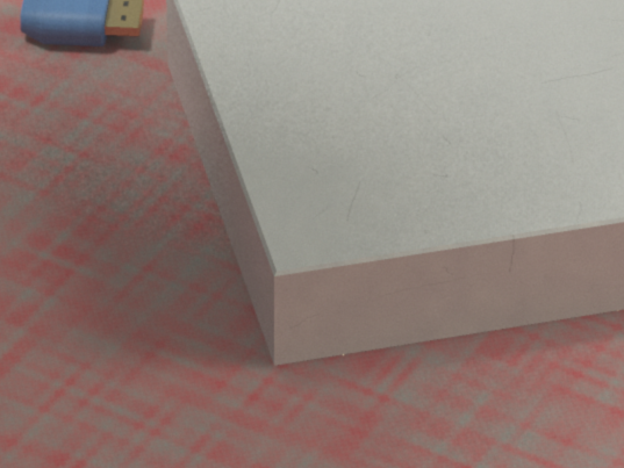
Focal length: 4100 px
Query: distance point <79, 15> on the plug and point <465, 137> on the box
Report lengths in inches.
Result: 4.9 inches
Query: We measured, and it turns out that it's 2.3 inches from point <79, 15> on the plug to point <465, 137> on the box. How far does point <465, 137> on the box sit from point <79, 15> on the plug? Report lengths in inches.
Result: 2.3 inches
